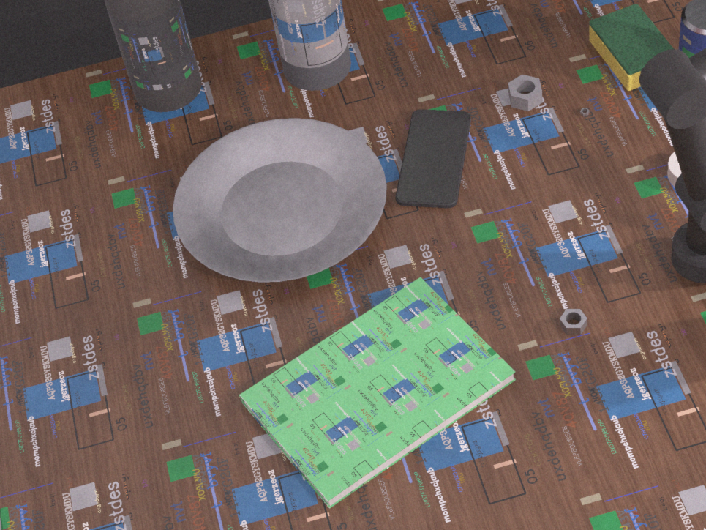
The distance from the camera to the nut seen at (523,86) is 1.86 m.
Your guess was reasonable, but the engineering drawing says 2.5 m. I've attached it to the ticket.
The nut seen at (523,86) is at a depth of 2.5 m.
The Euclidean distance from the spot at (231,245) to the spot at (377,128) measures 0.33 m.
